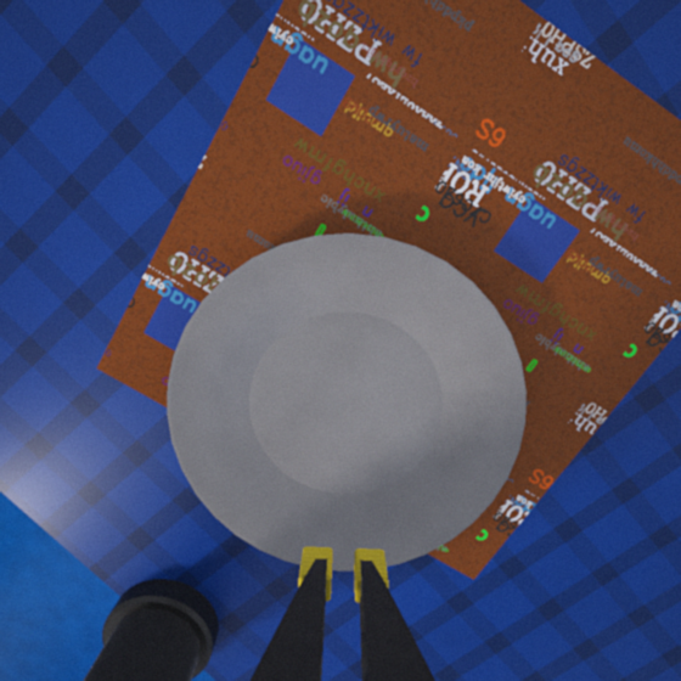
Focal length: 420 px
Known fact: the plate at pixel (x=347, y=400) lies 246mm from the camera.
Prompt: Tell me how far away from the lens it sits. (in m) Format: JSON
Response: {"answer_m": 0.246}

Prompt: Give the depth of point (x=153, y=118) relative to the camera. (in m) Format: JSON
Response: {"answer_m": 0.217}

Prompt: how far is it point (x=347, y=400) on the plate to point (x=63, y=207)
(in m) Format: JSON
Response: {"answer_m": 0.187}

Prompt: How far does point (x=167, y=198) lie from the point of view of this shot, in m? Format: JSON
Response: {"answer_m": 0.226}

